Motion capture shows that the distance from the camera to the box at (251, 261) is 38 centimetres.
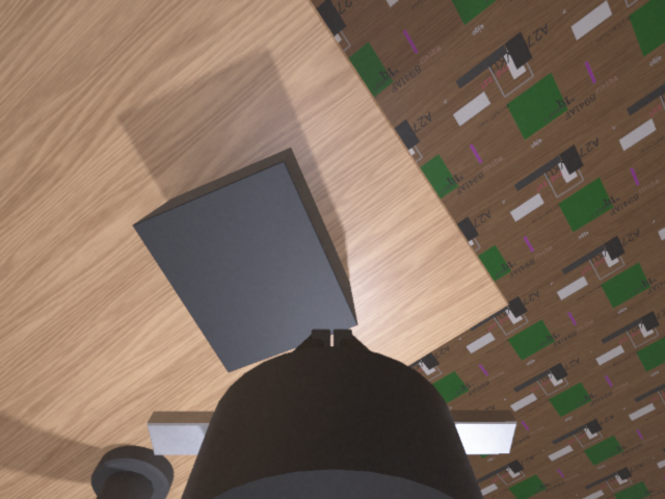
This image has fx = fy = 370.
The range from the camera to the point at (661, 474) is 223 centimetres.
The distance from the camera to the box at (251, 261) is 38 centimetres.
